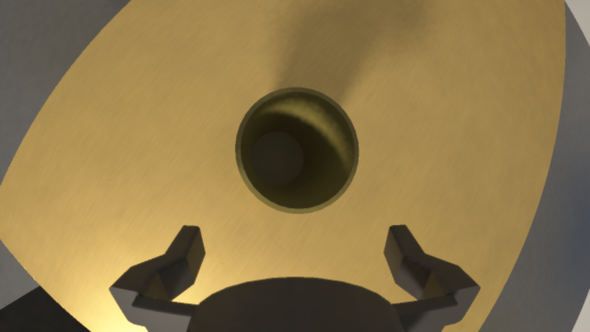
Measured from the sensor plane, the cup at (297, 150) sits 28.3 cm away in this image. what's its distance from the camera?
According to the information above, 28.3 cm.
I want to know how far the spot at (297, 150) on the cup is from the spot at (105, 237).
I get 22.4 cm.
